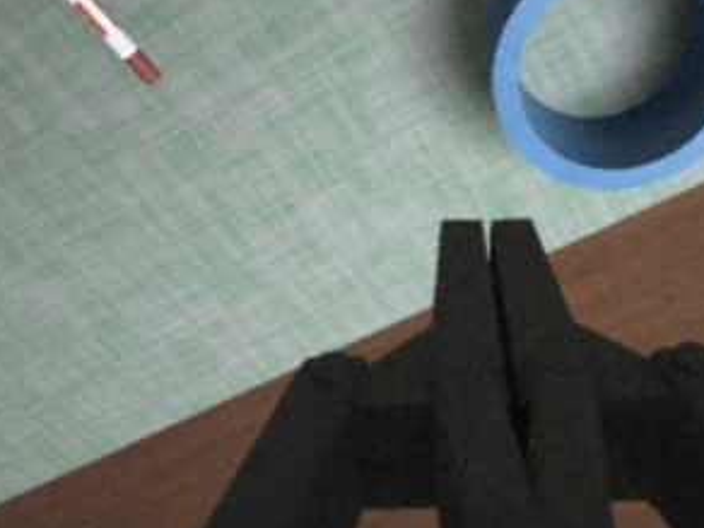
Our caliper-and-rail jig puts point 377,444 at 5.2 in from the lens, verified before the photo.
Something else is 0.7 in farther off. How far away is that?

5.9 in

